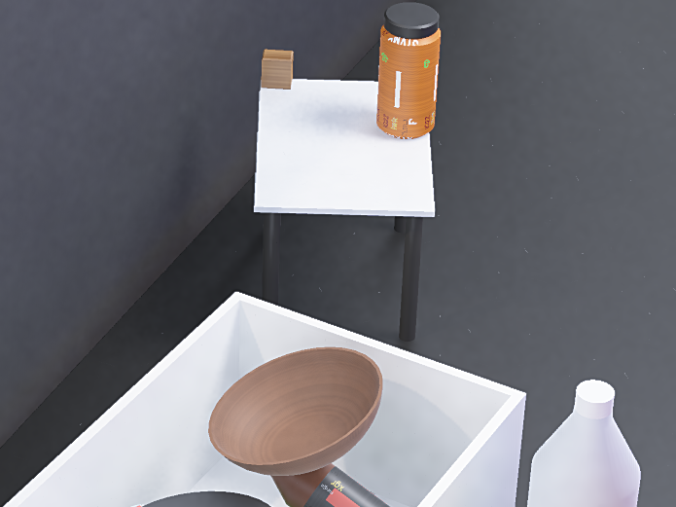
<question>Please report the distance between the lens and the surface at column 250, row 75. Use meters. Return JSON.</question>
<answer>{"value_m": 2.68}</answer>
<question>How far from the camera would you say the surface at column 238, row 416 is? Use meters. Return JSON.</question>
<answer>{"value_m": 2.07}</answer>
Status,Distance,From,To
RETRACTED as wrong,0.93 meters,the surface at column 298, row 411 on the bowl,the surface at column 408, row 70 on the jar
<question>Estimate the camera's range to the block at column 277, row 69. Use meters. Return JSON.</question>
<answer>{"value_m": 2.47}</answer>
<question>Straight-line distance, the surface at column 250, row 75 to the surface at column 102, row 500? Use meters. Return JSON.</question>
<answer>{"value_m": 0.79}</answer>
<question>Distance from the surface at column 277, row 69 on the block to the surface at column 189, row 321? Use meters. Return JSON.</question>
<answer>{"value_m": 0.29}</answer>
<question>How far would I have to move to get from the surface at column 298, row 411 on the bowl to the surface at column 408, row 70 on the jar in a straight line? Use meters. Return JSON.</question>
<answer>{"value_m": 0.44}</answer>
